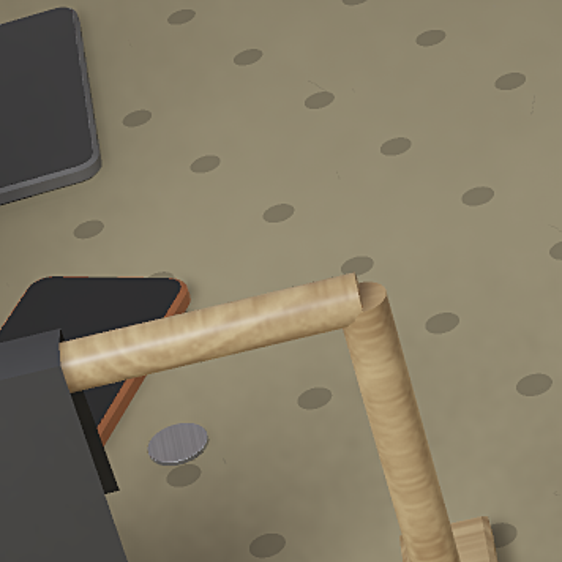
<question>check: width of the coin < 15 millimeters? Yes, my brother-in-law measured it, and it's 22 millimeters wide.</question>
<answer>No</answer>
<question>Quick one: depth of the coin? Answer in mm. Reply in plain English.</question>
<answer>Measured from the camera, the coin is 1117 millimeters away.</answer>
